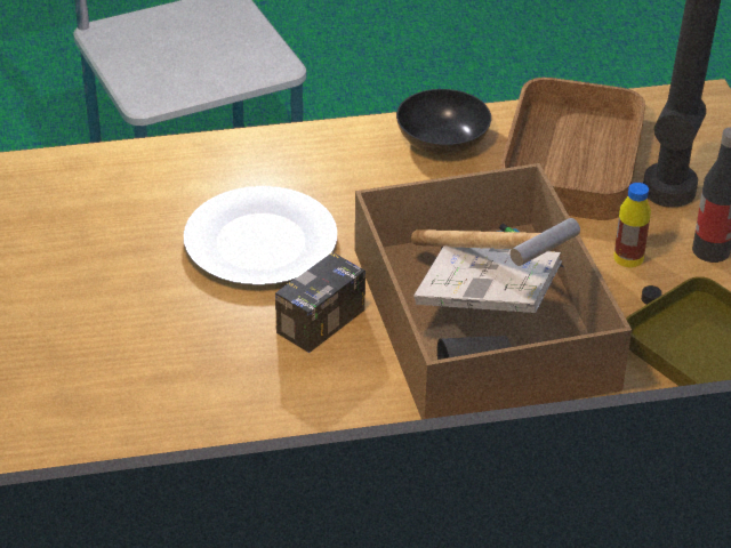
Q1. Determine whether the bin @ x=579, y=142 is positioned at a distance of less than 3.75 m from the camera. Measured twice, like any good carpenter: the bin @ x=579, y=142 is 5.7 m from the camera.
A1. No.

